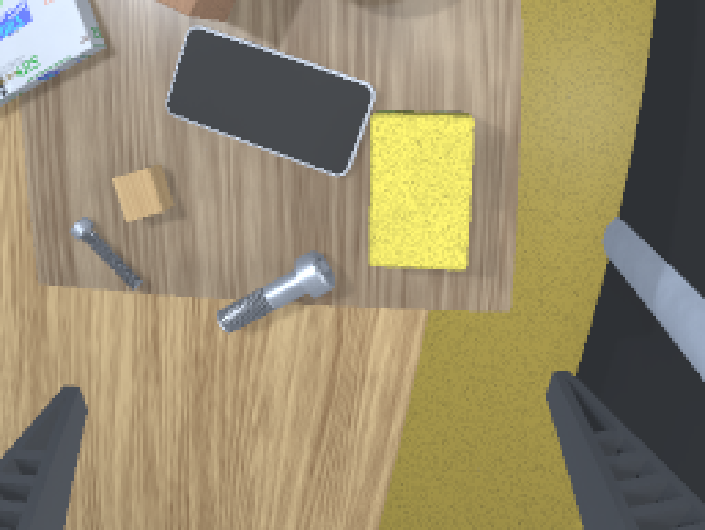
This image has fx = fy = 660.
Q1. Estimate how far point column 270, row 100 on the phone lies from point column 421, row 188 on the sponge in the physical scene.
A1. The direct distance between point column 421, row 188 on the sponge and point column 270, row 100 on the phone works out to 122 mm.

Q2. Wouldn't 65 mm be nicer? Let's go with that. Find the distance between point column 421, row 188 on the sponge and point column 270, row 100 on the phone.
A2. Straight-line distance, point column 421, row 188 on the sponge to point column 270, row 100 on the phone: 122 mm.

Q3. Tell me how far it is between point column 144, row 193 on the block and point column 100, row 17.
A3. Between point column 144, row 193 on the block and point column 100, row 17, the distance is 140 mm.

